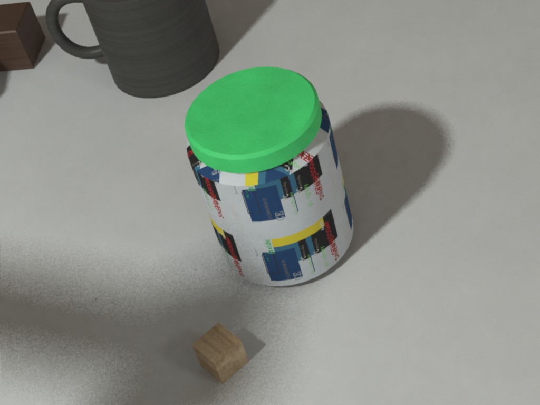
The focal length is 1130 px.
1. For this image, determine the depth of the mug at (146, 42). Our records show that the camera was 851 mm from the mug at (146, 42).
851 mm
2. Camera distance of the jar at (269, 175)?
about 654 mm
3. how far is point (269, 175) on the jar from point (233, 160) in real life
about 23 mm
